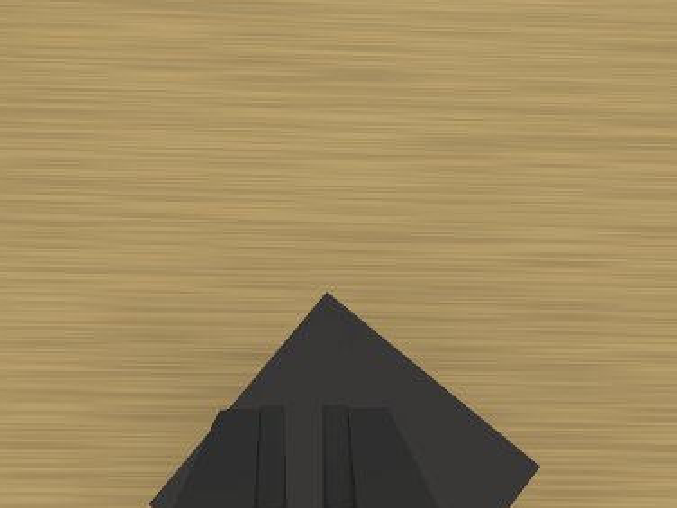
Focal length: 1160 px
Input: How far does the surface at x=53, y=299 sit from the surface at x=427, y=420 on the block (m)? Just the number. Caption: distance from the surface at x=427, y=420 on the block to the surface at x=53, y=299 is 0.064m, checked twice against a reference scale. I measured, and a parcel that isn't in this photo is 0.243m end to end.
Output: 0.064
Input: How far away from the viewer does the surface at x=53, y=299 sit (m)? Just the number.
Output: 0.173
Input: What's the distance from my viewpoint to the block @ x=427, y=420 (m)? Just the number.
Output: 0.141
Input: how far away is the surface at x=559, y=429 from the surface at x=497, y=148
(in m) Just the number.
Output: 0.045
